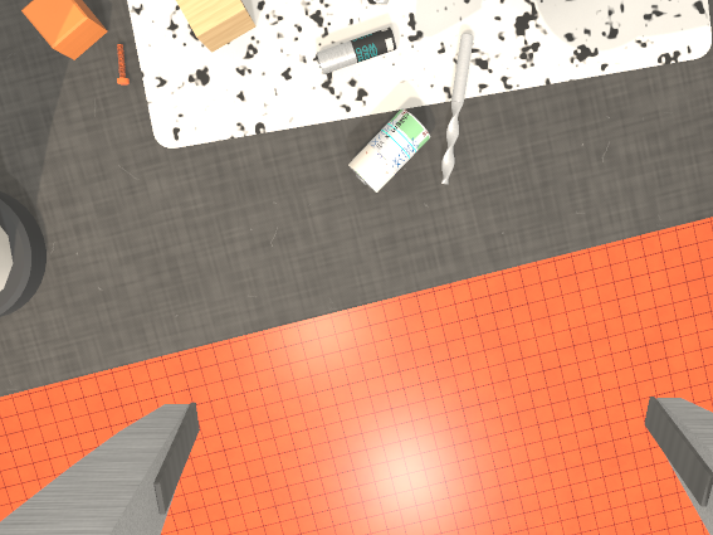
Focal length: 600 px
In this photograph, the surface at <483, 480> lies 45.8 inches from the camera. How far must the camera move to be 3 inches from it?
That comes to 42.8 inches.

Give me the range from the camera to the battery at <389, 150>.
It's 12.8 inches away.

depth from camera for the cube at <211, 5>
It's 12.4 inches away.

